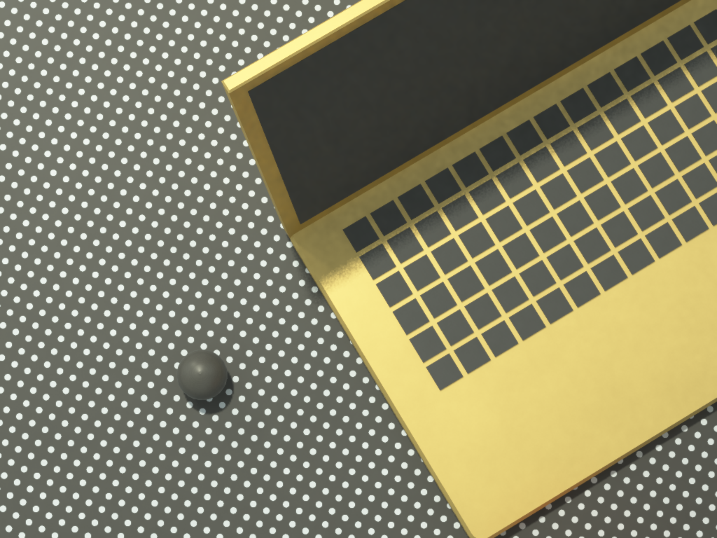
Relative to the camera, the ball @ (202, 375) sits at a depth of 1018 mm.
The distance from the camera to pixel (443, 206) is 1051 mm.
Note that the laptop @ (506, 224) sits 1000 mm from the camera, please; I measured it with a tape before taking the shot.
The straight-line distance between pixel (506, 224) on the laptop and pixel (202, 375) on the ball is 191 mm.
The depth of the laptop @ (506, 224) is 1000 mm.
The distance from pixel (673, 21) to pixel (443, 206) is 171 mm.
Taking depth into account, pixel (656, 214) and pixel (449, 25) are 193 mm apart.
